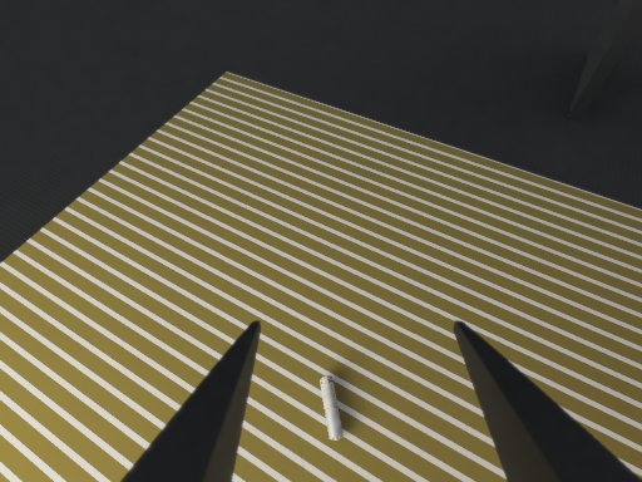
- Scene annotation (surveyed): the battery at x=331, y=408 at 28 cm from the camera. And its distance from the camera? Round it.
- 28 cm
